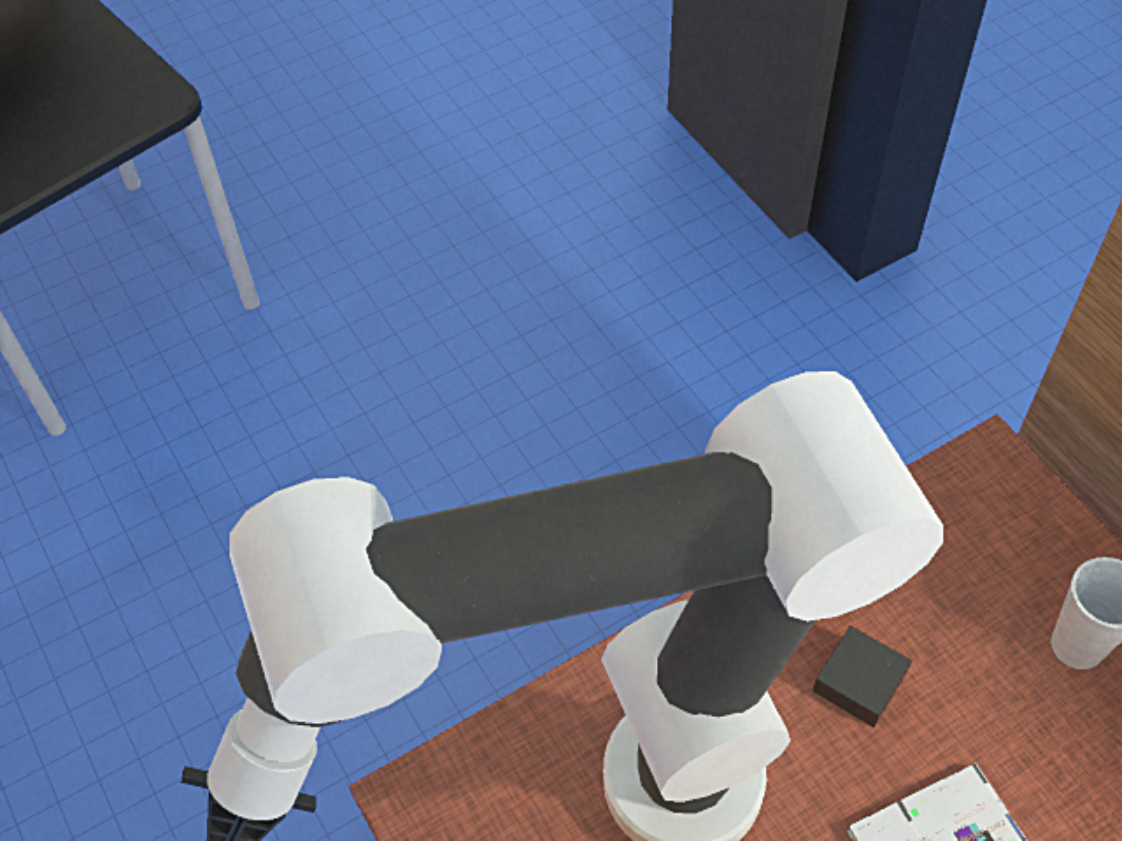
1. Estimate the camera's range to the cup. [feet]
4 ft.
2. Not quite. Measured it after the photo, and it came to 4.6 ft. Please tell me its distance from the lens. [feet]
4.6 ft.
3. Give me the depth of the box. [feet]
4.7 ft.
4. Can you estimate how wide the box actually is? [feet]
0.2 ft.
